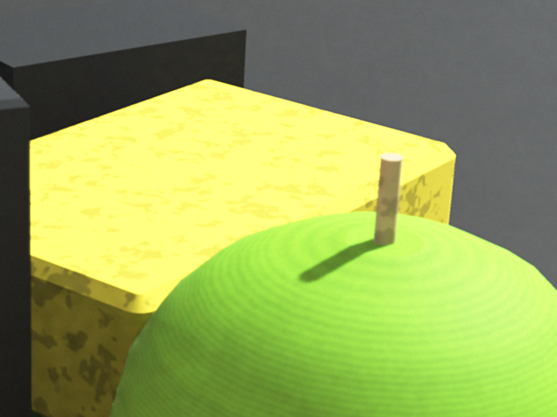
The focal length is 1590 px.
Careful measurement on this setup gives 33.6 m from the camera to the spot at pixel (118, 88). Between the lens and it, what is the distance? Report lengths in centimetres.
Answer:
That 33.6 m doesn't fit this picture. I'd estimate 33.6 cm.
